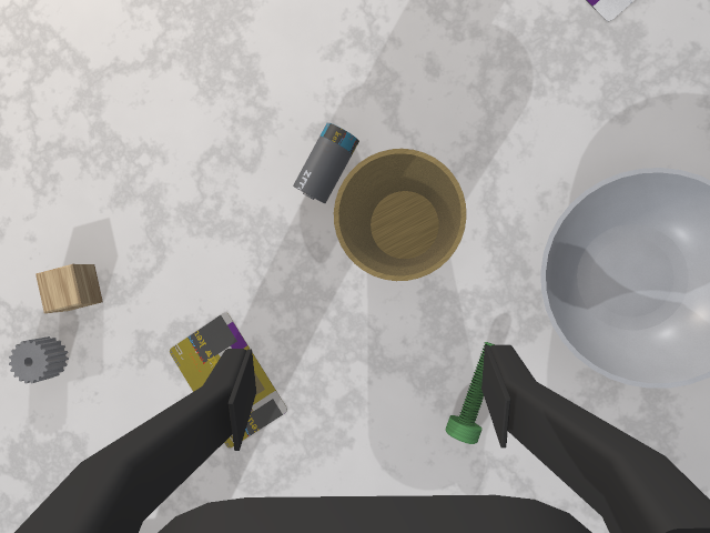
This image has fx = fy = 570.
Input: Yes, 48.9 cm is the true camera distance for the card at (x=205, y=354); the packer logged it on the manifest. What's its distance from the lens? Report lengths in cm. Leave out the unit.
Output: 48.9
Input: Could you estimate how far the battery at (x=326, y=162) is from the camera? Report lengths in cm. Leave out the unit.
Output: 44.8
